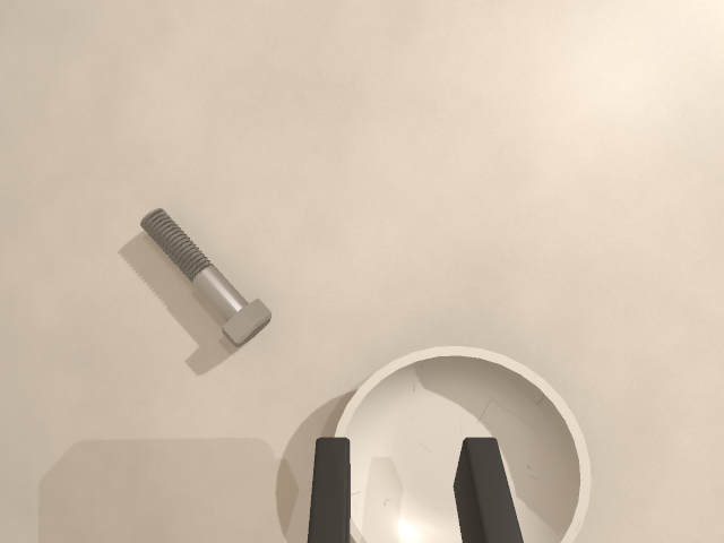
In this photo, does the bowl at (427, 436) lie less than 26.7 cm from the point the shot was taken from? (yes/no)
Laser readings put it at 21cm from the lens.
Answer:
yes
